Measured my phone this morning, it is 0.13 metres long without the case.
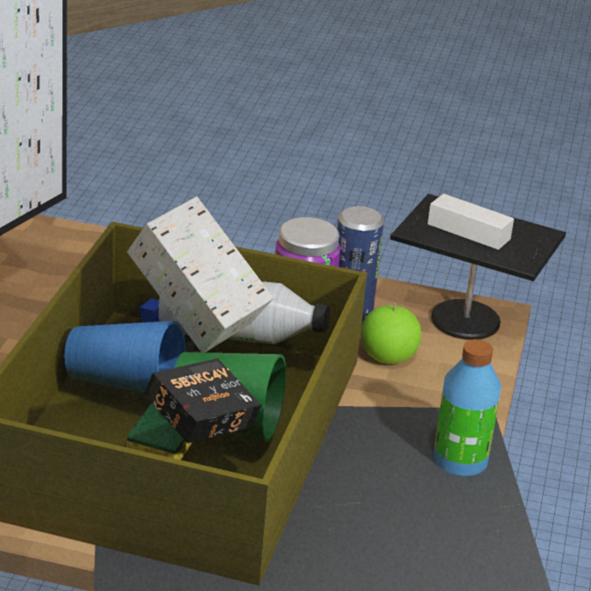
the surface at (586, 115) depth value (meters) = 4.1
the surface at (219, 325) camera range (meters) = 1.7
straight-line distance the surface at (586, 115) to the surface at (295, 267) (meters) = 2.4
